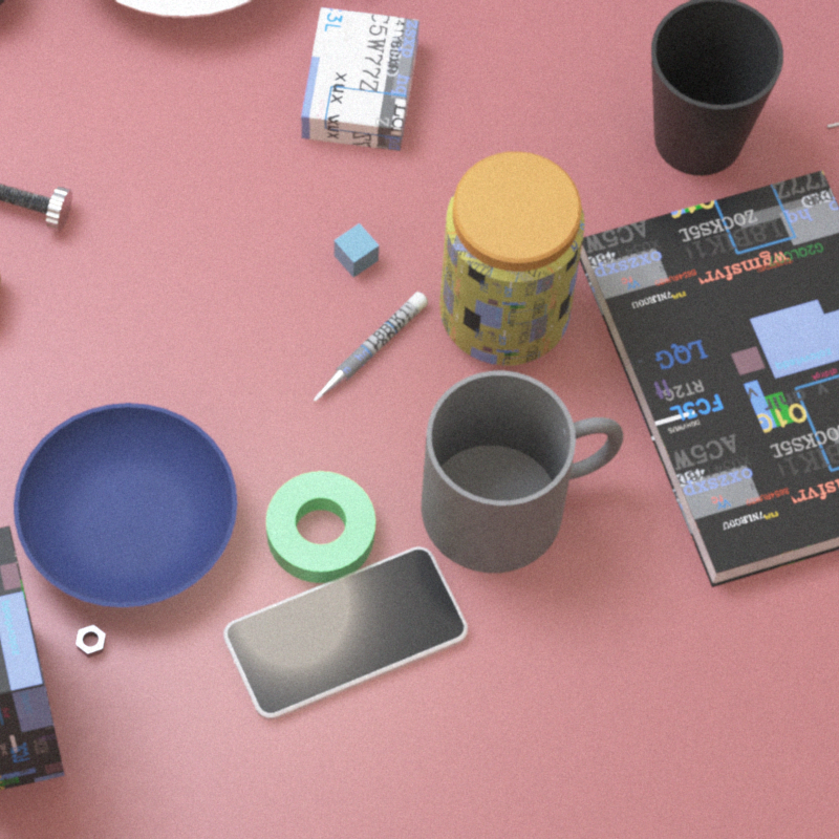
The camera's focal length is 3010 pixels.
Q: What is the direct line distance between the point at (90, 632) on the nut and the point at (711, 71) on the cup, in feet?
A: 1.8 feet
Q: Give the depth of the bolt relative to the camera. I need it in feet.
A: 6.5 feet
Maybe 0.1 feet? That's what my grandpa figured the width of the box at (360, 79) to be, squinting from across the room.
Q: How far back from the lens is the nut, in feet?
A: 6.1 feet
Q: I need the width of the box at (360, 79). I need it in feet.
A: 0.2 feet
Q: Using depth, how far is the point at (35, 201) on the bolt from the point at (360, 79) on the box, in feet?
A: 0.8 feet
